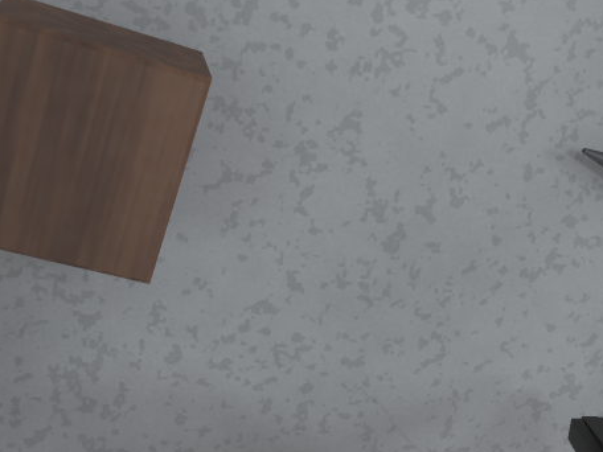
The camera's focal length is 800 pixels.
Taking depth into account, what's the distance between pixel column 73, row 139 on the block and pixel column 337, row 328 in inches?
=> 2.6in
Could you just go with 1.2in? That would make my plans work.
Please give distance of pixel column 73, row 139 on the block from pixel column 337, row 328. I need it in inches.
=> 2.6in
